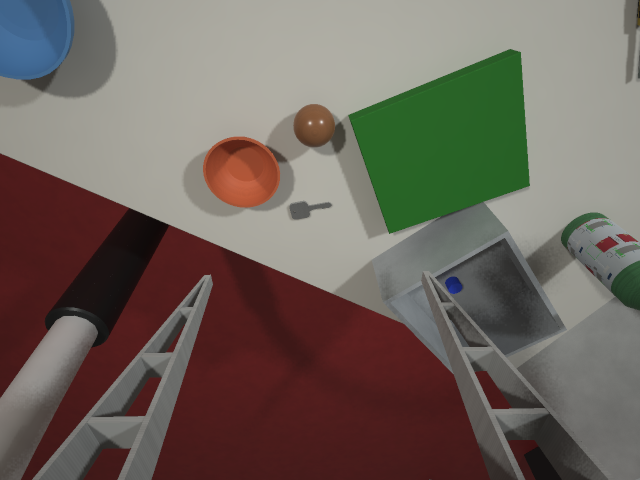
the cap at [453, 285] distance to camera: 21.4in
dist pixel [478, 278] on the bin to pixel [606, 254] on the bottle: 6.3in
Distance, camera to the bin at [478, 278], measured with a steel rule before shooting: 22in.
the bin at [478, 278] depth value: 22in
